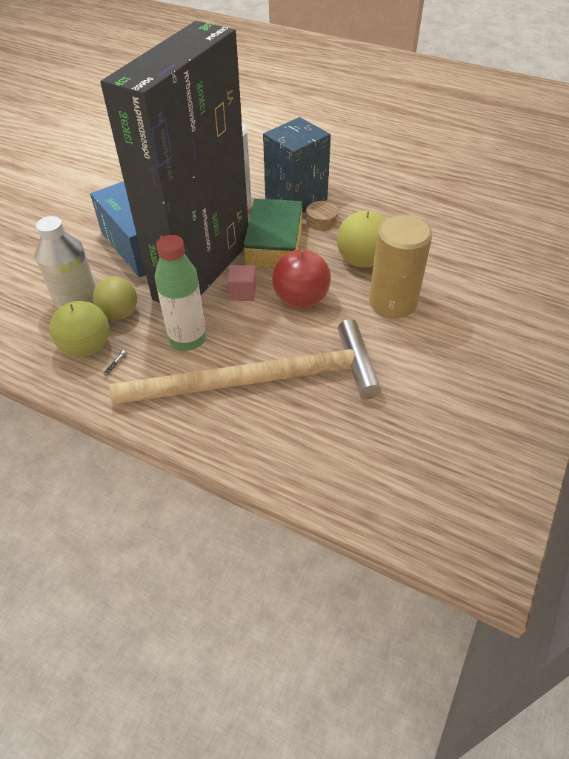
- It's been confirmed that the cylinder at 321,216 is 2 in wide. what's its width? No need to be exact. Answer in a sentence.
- The cylinder at 321,216 has a width of 2 in.
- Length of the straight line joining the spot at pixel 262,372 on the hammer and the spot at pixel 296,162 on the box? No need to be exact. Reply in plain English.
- Straight-line distance, the spot at pixel 262,372 on the hammer to the spot at pixel 296,162 on the box: 15 in.
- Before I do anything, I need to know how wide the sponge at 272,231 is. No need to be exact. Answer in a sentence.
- The span of the sponge at 272,231 from edge to edge is 3 in.
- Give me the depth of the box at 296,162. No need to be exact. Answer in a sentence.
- Along the camera's viewing axis, the box at 296,162 is 39 in out.
